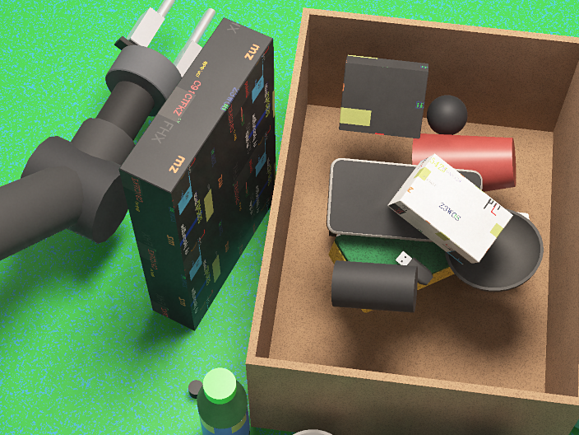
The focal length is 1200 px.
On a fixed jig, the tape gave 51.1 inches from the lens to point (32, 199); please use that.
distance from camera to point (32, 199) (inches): 51.1
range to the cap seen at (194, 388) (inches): 55.4
